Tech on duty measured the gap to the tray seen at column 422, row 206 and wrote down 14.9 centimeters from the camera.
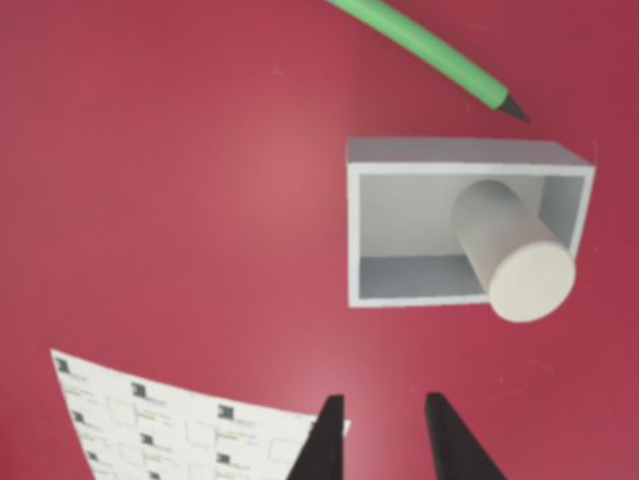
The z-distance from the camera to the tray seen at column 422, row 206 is 14.9 centimeters.
